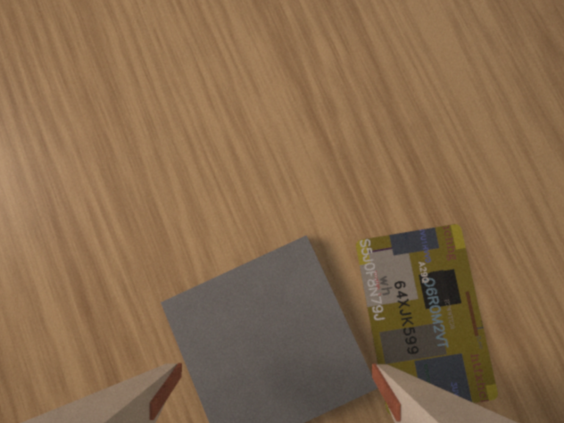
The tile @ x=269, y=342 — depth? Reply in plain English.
It's 182 mm away.
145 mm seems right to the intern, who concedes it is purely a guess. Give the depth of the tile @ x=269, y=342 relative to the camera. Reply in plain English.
Its depth is about 182 mm.
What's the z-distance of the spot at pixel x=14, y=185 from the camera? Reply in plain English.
206 mm from the camera.
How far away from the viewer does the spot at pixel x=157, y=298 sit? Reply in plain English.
About 196 mm from the camera.
